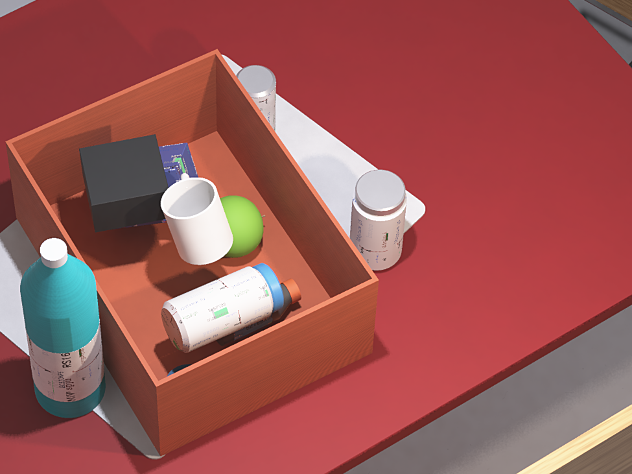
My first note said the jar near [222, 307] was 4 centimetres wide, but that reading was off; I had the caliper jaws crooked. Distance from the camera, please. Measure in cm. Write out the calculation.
Actual span ≈ 6.6 cm
Endpoints: (212, 282), (233, 332)
Span in pixels = √((233 - 212)² + (332 - 282)²) = 54 px
Focal length ≈ 2320 px
Depth = focal length × actual span / span in pixels = 2320 × 6.6 / 54 = 283.6 cm
